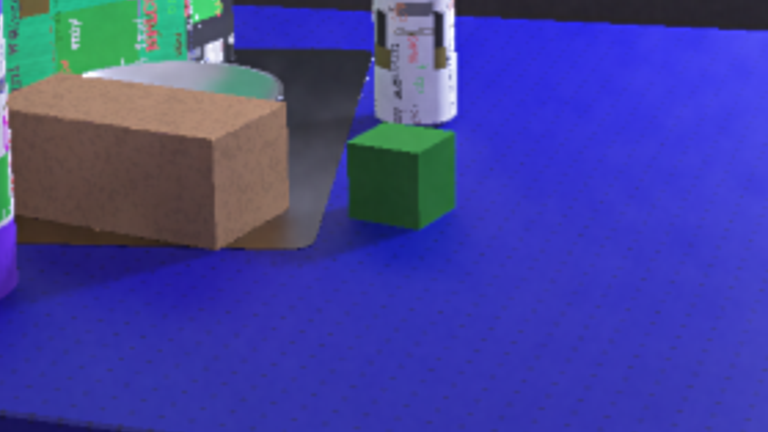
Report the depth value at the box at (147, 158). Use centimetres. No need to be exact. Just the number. 132
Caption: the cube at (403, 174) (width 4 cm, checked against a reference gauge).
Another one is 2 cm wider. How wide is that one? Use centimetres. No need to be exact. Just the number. 6
